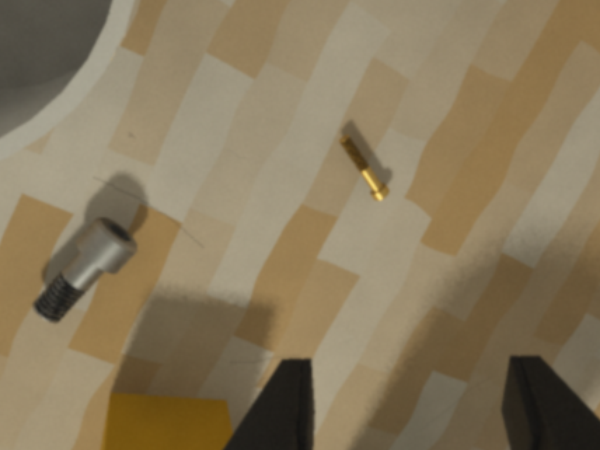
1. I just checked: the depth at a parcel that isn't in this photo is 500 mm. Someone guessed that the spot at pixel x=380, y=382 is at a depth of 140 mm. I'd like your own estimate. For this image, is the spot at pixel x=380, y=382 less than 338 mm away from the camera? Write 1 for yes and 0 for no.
1
